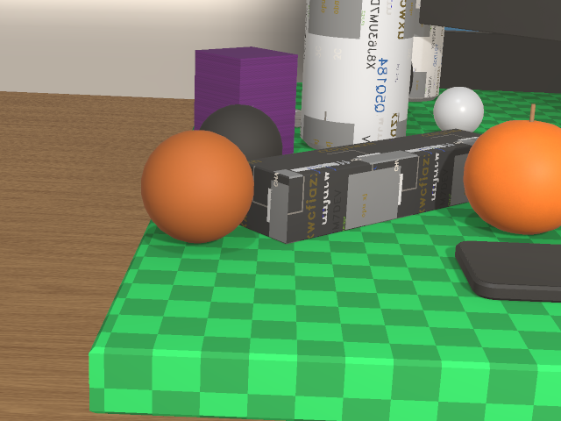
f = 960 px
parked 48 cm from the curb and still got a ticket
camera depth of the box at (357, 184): 55.5 cm
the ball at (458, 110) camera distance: 81.1 cm
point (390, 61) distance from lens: 72.9 cm
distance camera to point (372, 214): 57 cm
